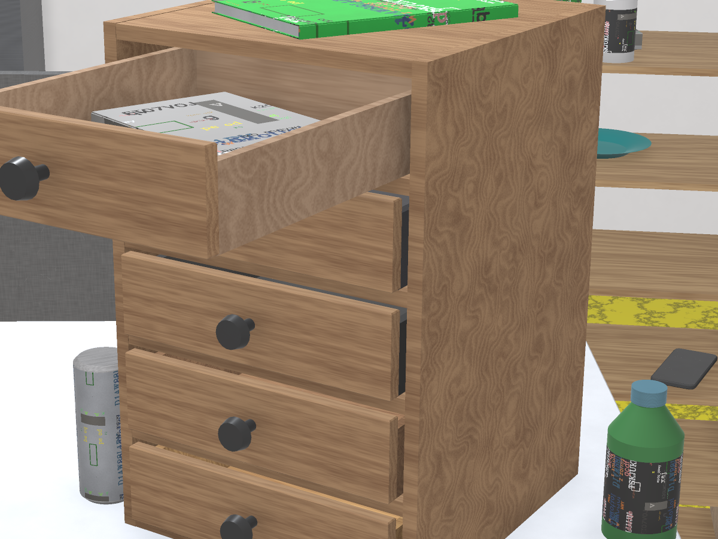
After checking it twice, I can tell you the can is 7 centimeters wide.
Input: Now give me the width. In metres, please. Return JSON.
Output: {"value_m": 0.07}
